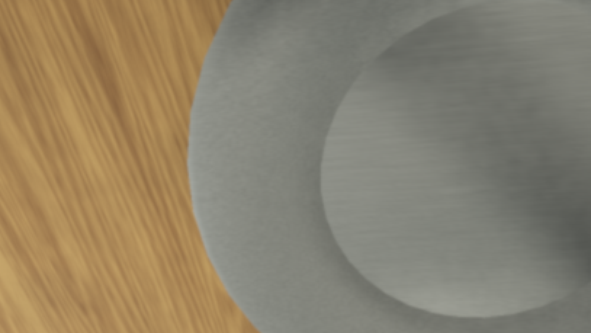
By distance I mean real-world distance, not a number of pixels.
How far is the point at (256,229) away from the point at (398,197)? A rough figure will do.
About 6 cm.
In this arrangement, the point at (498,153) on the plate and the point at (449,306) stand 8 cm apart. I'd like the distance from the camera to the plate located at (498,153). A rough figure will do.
About 21 cm.
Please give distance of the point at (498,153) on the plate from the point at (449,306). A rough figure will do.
8 cm.
